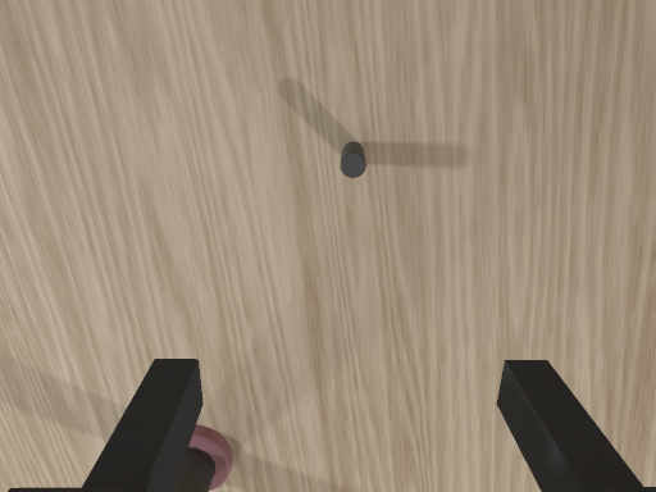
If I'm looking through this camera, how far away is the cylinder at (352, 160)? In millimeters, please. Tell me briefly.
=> It's roughly 376 mm from the lens.
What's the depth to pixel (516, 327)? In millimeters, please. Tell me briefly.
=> 503 mm.
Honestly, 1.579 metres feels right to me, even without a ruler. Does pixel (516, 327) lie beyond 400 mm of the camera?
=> yes
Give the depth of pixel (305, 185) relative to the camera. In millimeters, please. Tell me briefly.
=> 462 mm or so.
